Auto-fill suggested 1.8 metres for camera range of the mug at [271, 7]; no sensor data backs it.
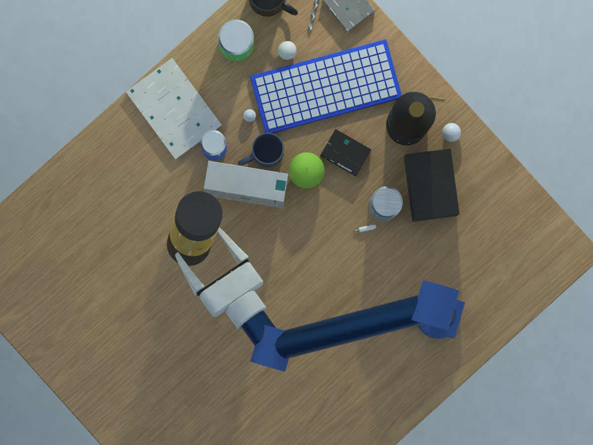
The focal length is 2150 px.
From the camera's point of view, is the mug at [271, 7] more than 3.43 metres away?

yep

